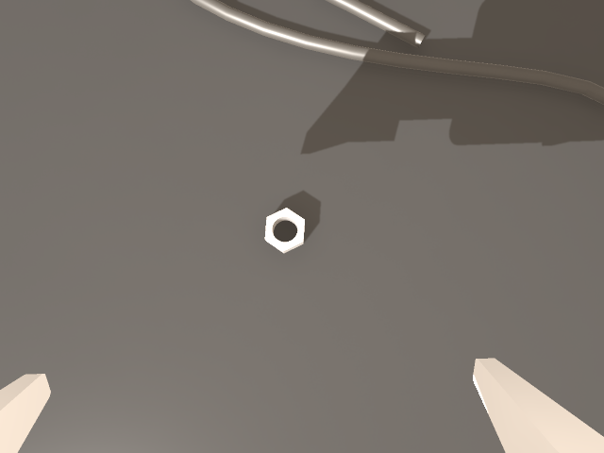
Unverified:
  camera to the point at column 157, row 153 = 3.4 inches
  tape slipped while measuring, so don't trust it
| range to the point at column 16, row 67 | 7.4 inches |
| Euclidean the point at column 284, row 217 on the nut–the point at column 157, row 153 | 2.6 inches |
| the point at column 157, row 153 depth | 7.2 inches |
